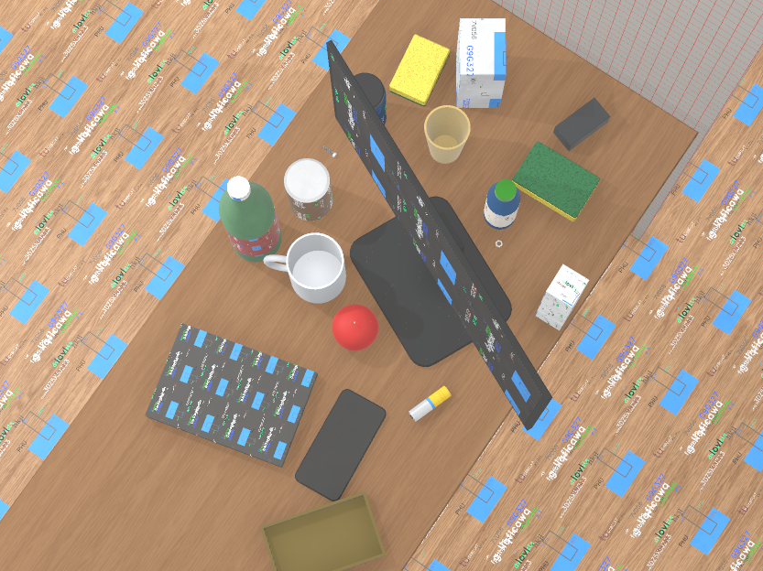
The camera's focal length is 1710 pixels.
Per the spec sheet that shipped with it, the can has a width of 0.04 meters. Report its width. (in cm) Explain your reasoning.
True size = 4.0 cm, as given
No estimate is needed, so the answer is 4.0 cm.
